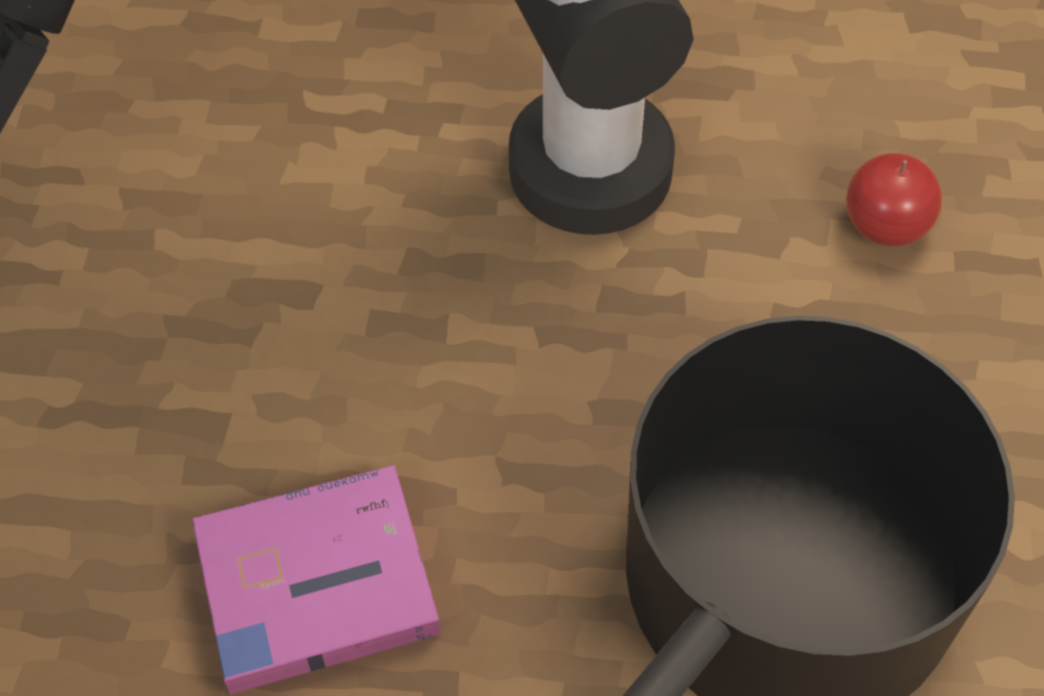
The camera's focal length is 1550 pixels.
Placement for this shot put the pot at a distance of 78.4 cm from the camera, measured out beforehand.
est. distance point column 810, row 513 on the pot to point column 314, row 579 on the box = 24.9 cm
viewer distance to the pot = 78.4 cm
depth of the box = 74.4 cm
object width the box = 10.1 cm
